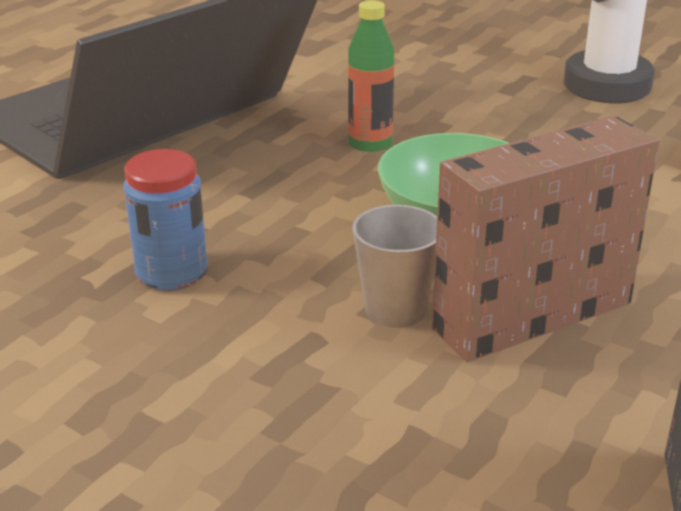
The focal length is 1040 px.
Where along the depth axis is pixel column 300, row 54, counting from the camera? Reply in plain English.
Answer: The range from the camera to pixel column 300, row 54 is 62.7 inches.
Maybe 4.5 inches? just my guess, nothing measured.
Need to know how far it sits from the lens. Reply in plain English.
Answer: Measured from the camera, pixel column 300, row 54 is 62.7 inches away.
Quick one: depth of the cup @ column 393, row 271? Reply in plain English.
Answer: The cup @ column 393, row 271 is at a depth of 37.6 inches.
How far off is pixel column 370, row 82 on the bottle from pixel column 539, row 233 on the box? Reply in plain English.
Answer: From pixel column 539, row 233 on the box to pixel column 370, row 82 on the bottle it is 16.5 inches.
